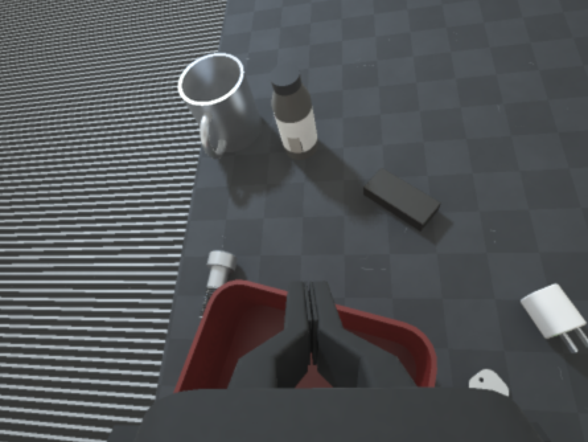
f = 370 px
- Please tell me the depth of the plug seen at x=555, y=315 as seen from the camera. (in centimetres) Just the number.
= 30.7
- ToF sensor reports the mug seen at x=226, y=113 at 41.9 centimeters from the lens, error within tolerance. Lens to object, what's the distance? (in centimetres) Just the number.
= 41.9
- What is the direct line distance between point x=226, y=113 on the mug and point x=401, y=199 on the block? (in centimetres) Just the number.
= 21.6
